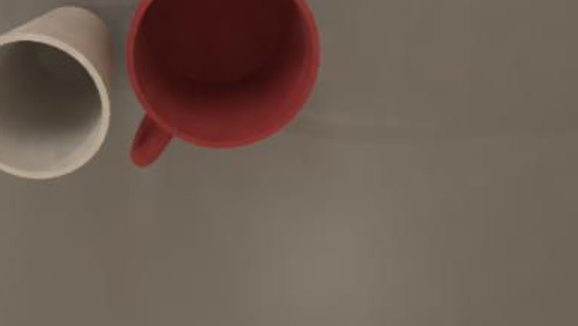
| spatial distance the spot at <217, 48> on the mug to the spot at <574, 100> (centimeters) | 22.1 |
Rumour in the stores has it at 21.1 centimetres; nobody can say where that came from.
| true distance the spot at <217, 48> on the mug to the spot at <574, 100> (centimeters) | 22.1 |
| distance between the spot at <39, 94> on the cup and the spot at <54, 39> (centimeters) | 9.4 |
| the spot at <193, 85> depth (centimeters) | 38.8 |
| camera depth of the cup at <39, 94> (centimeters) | 36 |
